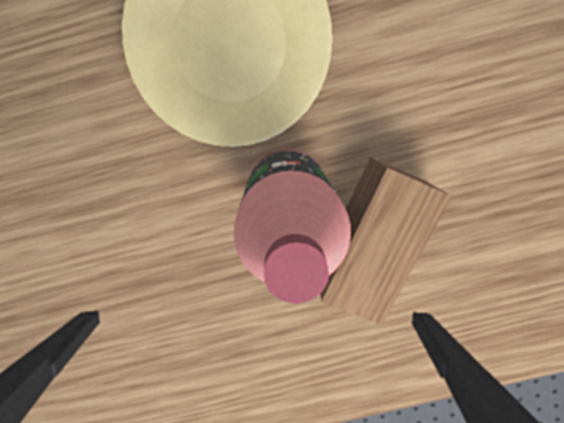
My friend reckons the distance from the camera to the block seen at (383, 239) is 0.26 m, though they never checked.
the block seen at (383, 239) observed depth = 0.33 m
